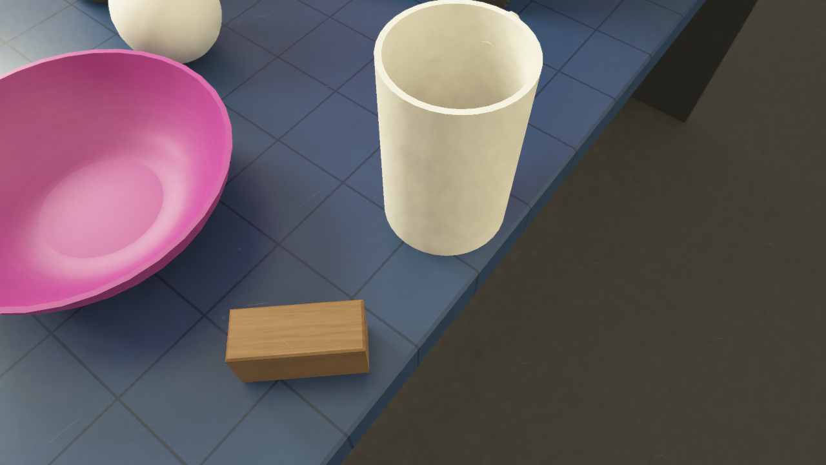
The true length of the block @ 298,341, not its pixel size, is 6.1 cm.
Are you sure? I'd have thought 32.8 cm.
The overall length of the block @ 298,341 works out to 6.1 cm.
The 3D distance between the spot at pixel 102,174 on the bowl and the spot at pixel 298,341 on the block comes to 17.6 cm.
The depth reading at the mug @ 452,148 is 23.3 cm.
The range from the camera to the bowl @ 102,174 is 33.3 cm.
